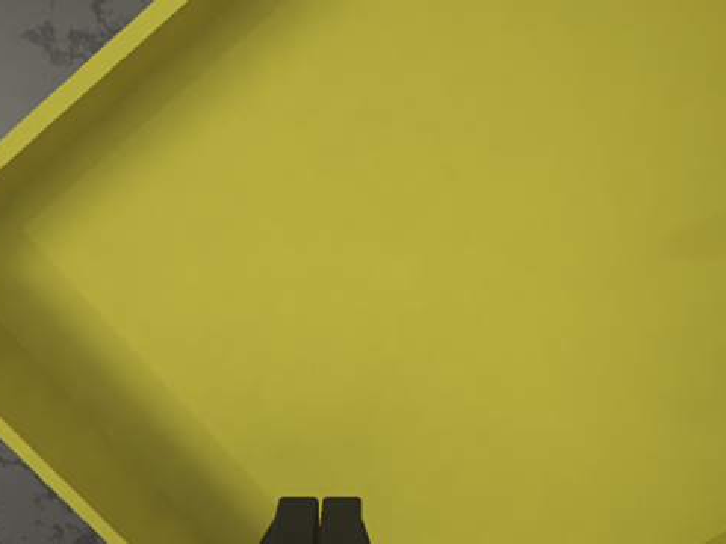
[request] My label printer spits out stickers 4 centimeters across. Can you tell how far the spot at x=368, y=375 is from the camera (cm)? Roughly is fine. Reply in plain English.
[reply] The z-distance from the camera to the spot at x=368, y=375 is 23 centimeters.
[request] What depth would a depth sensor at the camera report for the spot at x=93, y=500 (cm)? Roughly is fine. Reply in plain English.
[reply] The z-distance from the camera to the spot at x=93, y=500 is 22 centimeters.
